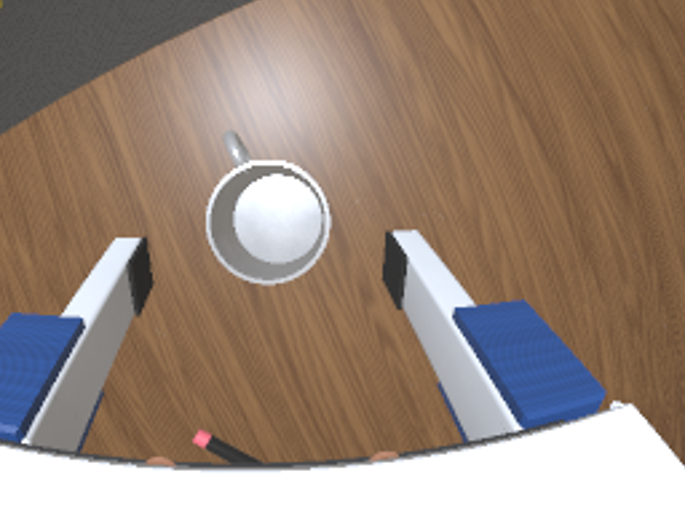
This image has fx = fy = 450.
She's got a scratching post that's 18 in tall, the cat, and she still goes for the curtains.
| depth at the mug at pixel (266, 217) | 16 in |
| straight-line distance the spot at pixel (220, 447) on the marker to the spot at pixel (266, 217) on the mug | 9 in |
